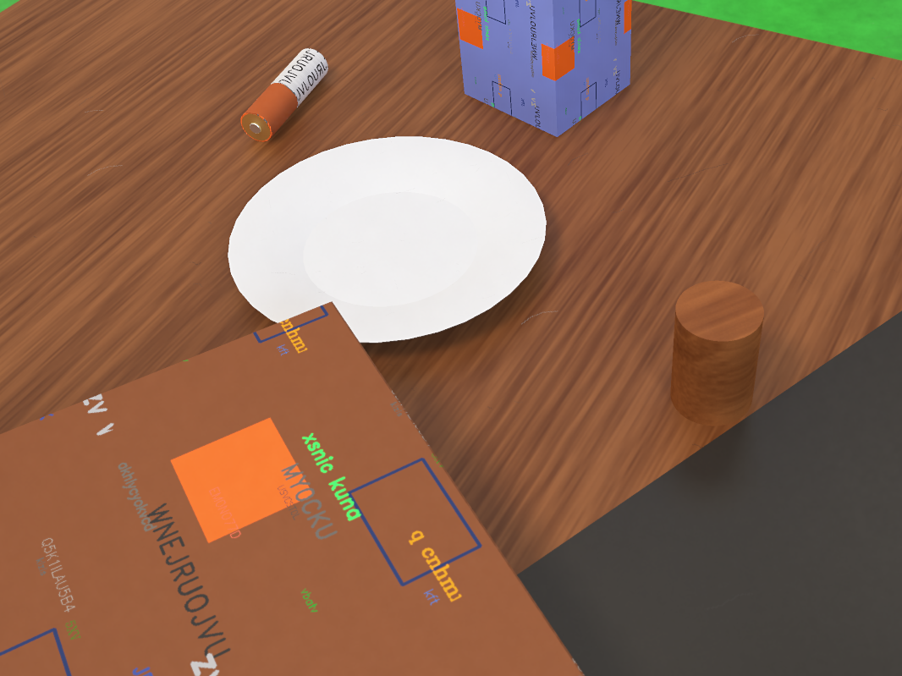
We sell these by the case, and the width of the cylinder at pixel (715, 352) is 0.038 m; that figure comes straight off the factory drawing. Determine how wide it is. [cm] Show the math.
Actual size ≈ 3.8 cm (from the question)
No estimate is needed, so the answer is 3.8 cm.
